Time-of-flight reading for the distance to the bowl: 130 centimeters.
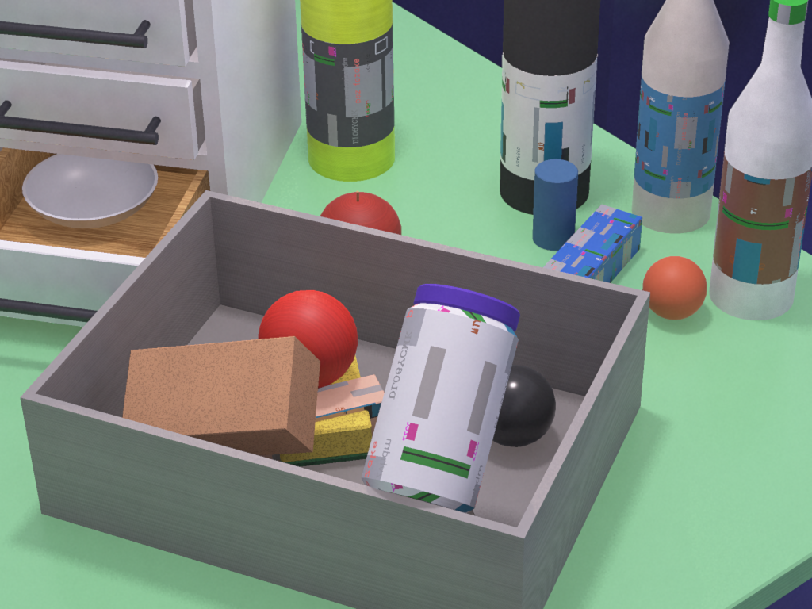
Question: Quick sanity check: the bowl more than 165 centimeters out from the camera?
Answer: nope

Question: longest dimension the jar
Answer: 11 centimeters

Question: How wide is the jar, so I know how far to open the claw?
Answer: 6 centimeters

